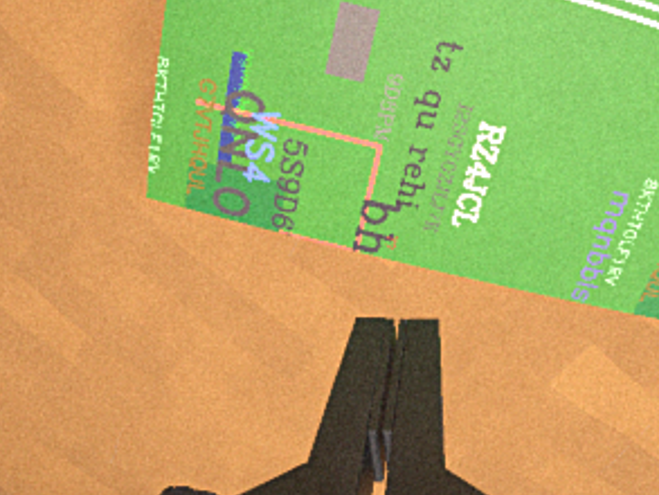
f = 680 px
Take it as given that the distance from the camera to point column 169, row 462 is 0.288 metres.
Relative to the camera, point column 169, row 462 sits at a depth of 0.288 metres.
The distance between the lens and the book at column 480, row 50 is 0.167 metres.
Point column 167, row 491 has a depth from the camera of 0.077 metres.
